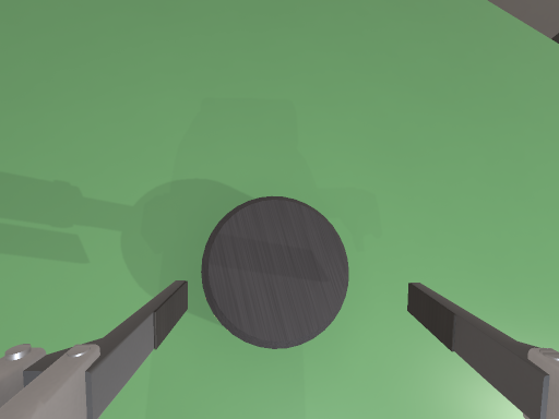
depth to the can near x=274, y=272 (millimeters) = 139
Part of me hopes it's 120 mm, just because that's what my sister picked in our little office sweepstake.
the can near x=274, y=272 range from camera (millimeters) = 139
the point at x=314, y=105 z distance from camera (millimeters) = 229
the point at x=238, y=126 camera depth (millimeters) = 207
